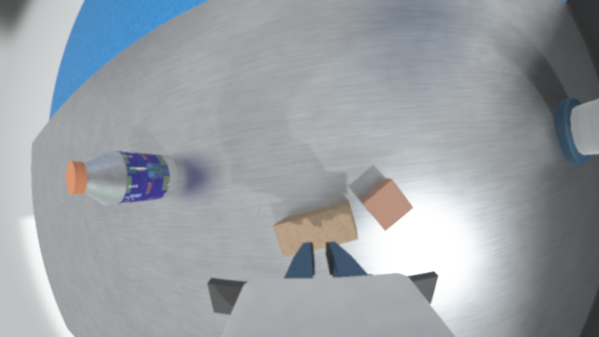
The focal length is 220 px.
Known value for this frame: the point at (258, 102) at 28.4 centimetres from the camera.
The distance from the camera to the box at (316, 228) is 22.2 centimetres.
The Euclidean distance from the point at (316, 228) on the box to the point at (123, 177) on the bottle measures 23.4 centimetres.
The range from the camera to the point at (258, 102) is 28.4 centimetres.
